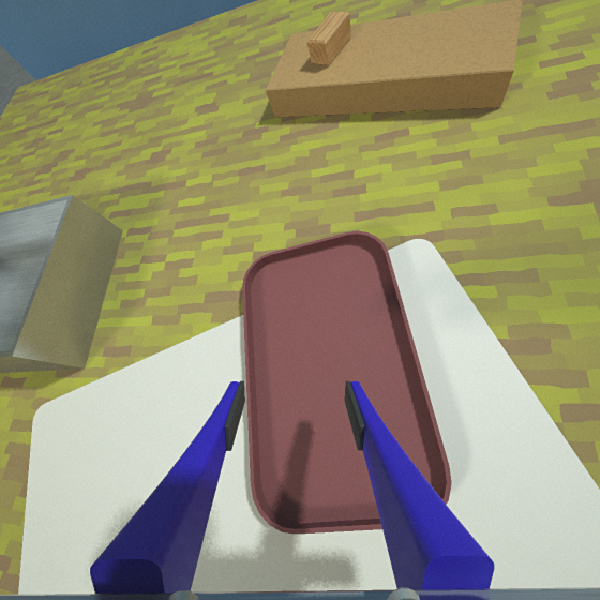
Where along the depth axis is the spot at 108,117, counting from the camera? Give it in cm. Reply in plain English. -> The spot at 108,117 is at a depth of 37 cm.
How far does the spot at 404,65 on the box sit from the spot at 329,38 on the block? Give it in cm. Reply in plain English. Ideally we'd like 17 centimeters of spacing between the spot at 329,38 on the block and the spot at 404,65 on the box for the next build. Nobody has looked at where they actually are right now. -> The spot at 329,38 on the block and the spot at 404,65 on the box are 6.3 cm apart.
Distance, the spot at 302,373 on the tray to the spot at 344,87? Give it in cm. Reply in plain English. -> A straight line from the spot at 302,373 on the tray to the spot at 344,87 would be 22.3 cm long.
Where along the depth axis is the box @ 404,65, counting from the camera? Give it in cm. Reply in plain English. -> Along the camera's viewing axis, the box @ 404,65 is 22 cm out.
